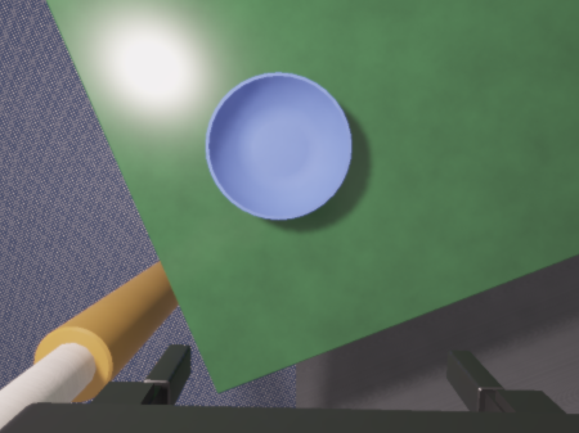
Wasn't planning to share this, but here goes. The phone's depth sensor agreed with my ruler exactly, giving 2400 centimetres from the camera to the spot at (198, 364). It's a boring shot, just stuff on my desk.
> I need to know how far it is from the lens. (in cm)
Roughly 120.7 centimetres. The 2400 centimetres figure must have the wrong number or unit.
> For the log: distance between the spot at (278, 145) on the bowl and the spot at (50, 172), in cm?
Approx. 102.2 centimetres
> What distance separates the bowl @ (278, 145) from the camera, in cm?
Approx. 41.3 centimetres
